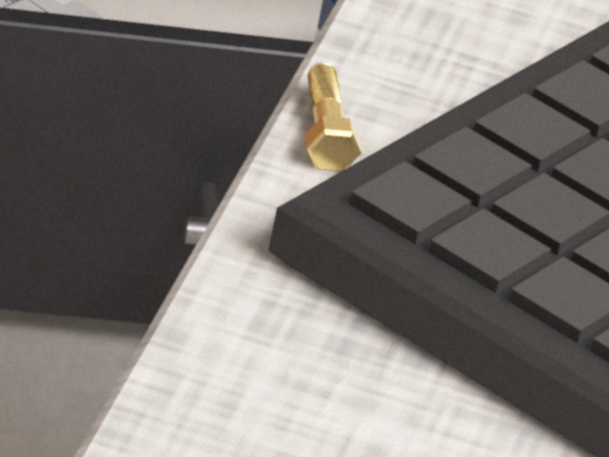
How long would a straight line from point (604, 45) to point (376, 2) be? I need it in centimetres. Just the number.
5.3
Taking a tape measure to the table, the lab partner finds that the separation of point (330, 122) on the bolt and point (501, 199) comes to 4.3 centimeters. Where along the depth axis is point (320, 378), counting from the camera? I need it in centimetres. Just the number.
87.6
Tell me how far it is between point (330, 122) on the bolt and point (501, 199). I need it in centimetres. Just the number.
4.3
